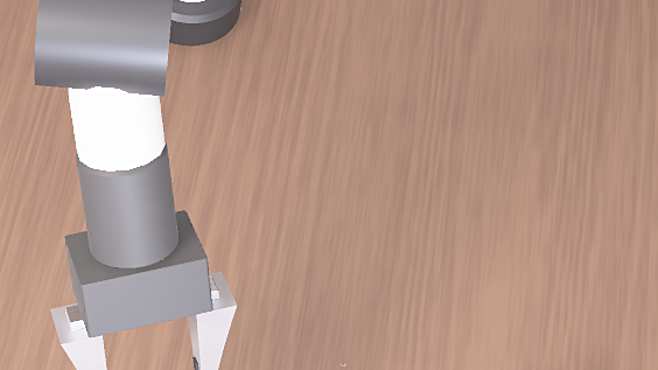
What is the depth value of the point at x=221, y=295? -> 1044 mm
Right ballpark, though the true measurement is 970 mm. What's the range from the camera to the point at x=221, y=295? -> 970 mm
